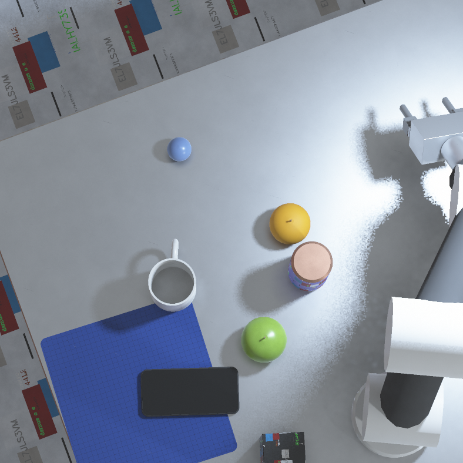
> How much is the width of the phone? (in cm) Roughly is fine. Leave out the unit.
8
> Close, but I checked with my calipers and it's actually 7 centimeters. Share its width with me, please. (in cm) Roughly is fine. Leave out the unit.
7
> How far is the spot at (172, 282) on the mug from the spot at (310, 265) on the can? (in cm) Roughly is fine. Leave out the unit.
23
